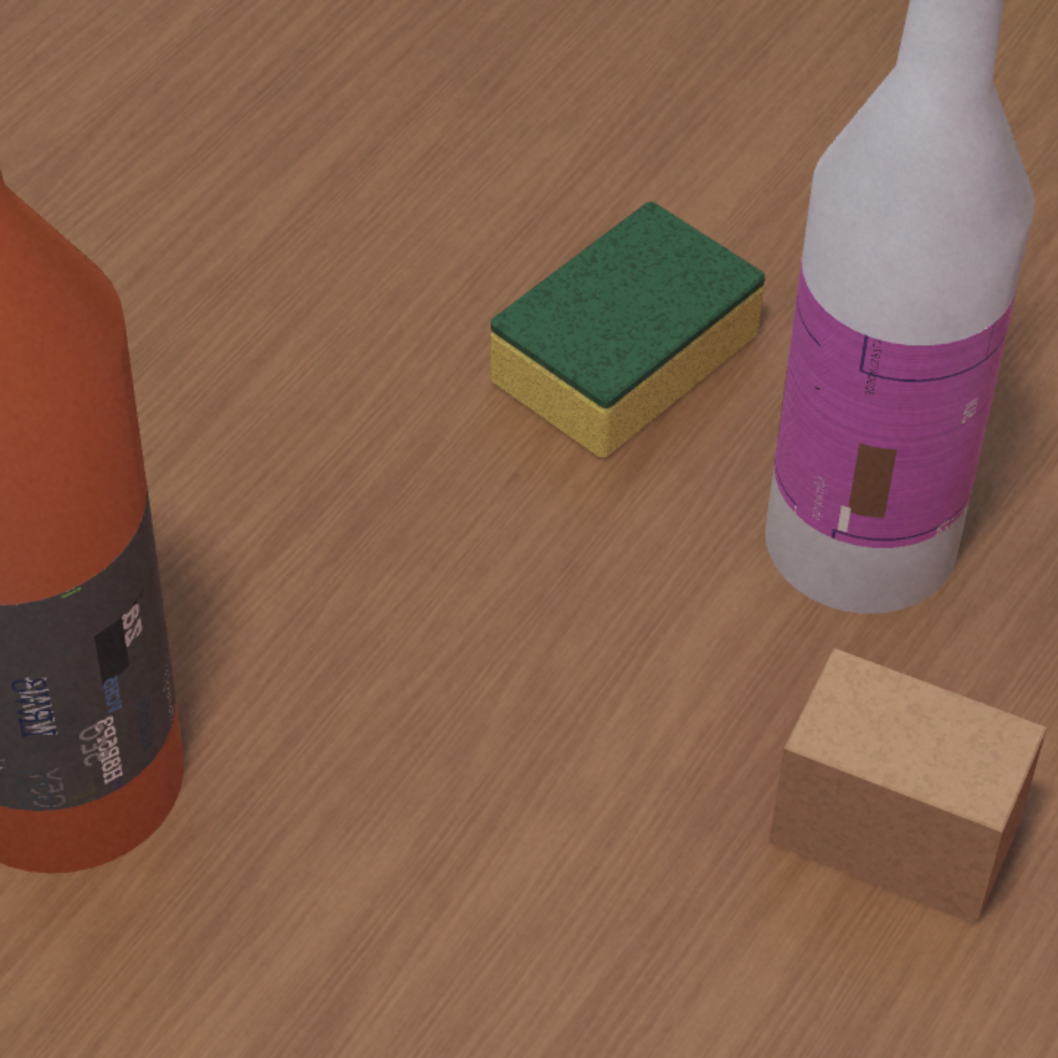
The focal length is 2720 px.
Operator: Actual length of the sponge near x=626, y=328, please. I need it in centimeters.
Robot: 10.6 centimeters
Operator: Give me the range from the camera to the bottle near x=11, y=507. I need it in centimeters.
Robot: 81.7 centimeters
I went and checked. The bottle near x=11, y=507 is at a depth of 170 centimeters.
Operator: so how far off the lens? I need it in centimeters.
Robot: 170 centimeters
